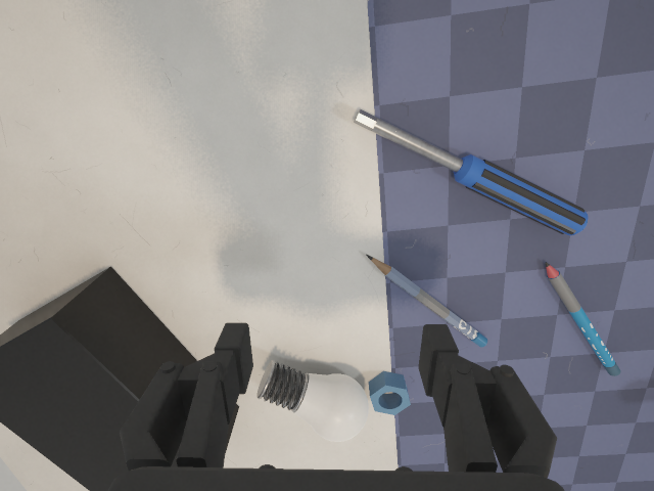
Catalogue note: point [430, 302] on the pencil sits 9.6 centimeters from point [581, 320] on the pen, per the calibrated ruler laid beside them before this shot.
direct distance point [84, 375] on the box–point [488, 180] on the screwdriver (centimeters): 23.8
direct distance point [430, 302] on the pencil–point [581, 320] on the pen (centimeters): 9.6
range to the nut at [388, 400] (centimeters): 26.9
